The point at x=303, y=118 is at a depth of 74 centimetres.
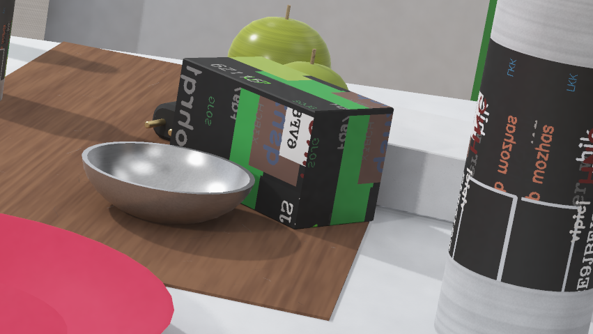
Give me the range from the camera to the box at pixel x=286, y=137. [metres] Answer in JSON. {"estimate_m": 0.748}
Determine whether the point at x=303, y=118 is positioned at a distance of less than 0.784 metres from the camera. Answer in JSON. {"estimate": true}
